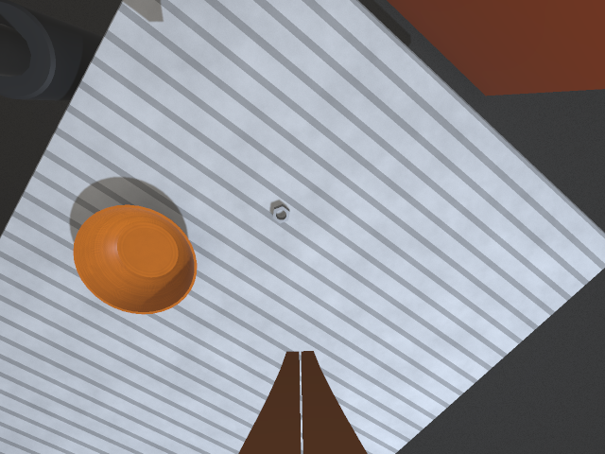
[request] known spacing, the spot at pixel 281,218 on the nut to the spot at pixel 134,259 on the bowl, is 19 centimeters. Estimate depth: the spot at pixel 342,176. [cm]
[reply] Approximately 40.1 centimeters
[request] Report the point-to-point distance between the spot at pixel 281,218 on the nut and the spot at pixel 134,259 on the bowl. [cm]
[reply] 19 centimeters
